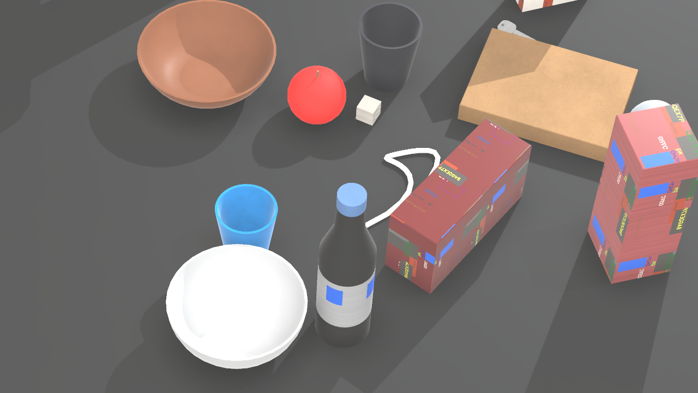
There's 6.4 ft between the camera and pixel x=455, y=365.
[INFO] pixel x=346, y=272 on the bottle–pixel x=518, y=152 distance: 0.9 ft
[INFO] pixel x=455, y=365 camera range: 6.4 ft
